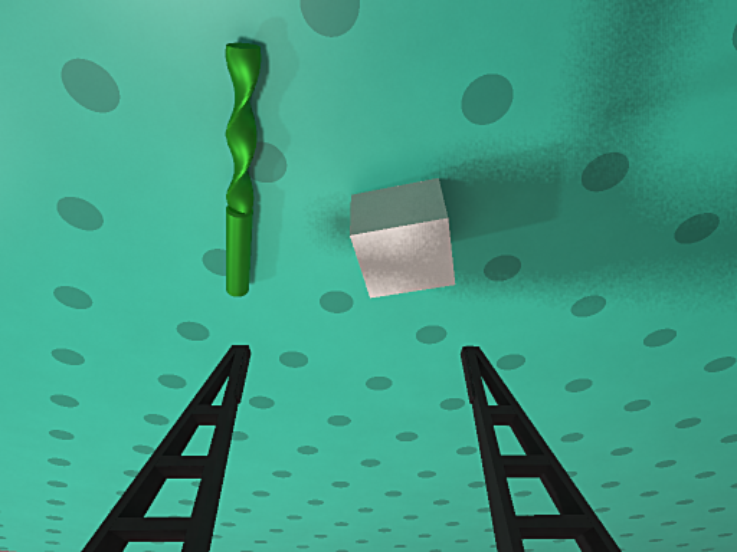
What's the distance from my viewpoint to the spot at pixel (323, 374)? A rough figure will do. 26cm.
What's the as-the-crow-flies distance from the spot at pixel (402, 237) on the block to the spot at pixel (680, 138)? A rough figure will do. 11cm.
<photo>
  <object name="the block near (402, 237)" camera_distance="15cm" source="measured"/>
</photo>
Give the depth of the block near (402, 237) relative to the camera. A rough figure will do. 15cm.
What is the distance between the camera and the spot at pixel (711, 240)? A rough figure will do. 19cm.
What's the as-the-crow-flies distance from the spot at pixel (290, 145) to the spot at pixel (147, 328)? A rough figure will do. 14cm.
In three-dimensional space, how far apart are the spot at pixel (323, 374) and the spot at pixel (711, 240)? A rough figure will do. 21cm.
